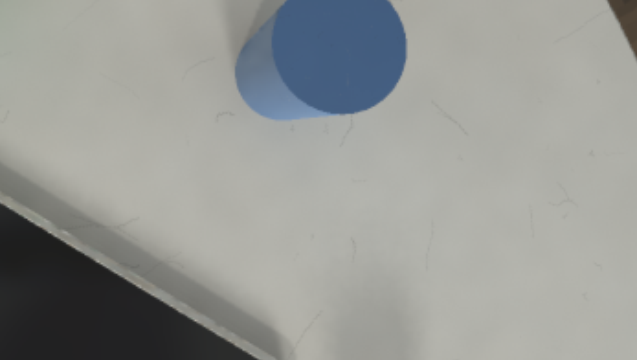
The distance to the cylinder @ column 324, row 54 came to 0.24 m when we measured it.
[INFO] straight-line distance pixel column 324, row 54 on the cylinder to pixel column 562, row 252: 0.2 m
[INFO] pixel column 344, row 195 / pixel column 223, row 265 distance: 0.06 m
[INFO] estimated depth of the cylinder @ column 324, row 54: 0.24 m
